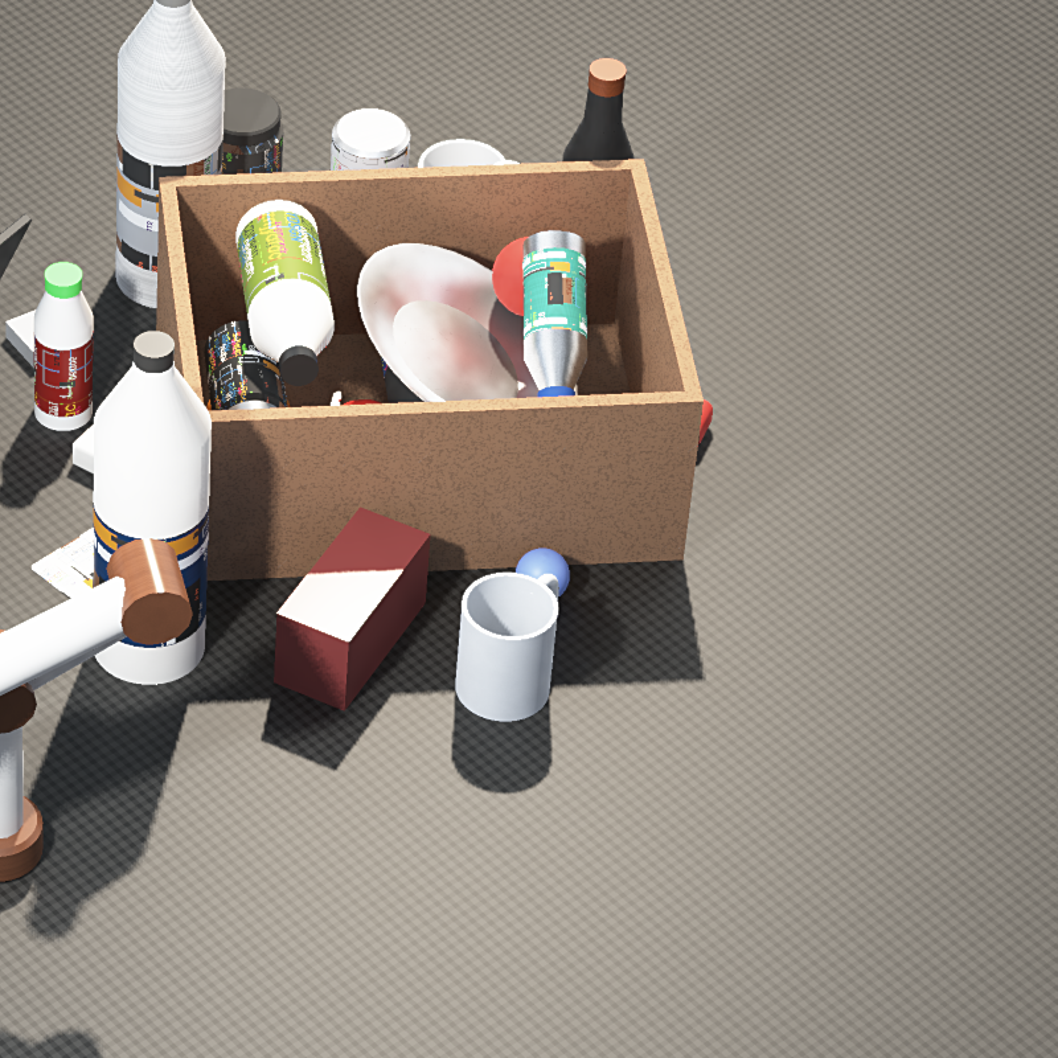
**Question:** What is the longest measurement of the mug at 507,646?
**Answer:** 0.11 m.

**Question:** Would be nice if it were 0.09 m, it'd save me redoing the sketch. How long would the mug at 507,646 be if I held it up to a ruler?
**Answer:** 0.11 m.

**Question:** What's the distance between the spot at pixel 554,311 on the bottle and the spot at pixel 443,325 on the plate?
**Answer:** 0.12 m.

